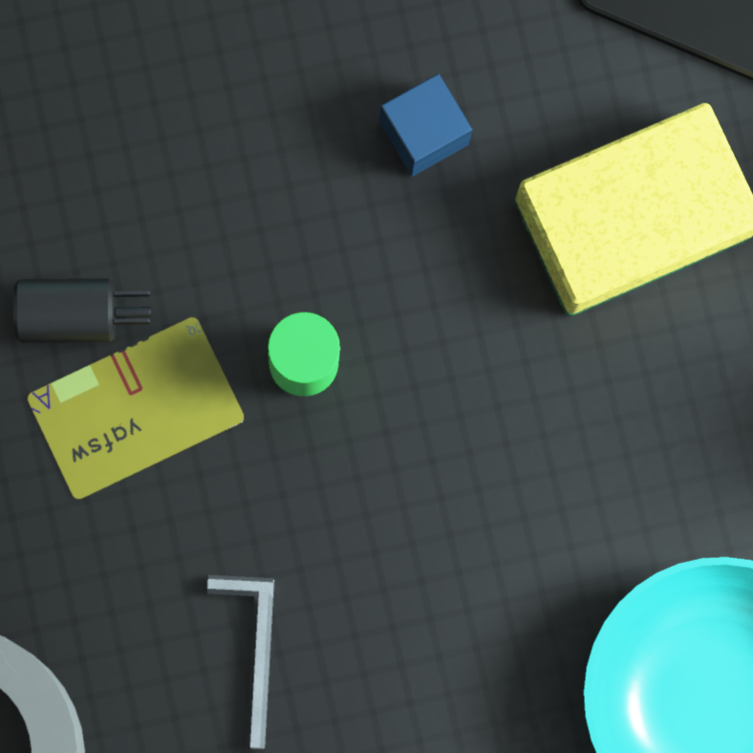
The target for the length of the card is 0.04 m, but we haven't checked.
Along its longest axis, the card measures 0.09 m.
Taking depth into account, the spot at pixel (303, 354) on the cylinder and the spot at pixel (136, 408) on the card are 0.09 m apart.
